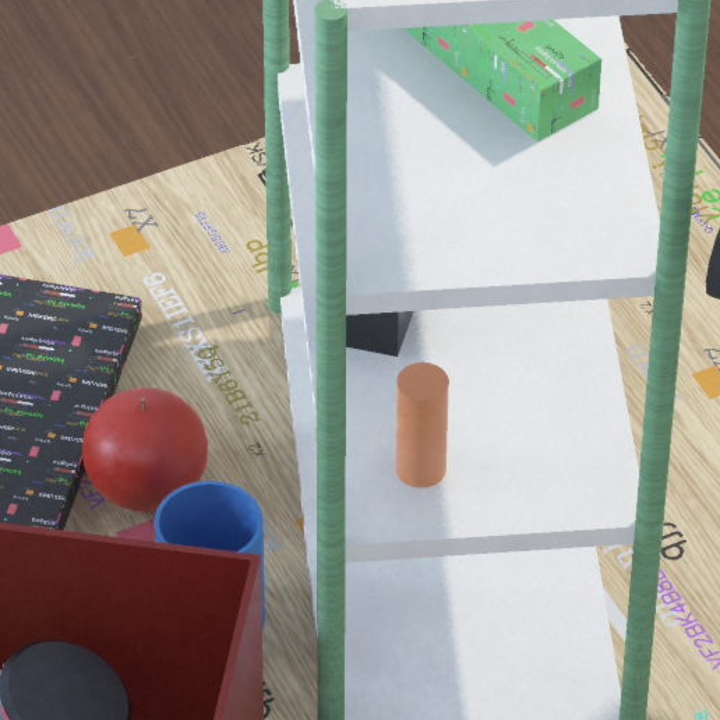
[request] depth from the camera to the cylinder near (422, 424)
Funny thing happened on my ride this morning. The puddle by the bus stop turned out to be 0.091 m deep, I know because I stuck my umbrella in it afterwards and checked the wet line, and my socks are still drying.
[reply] 2.38 m
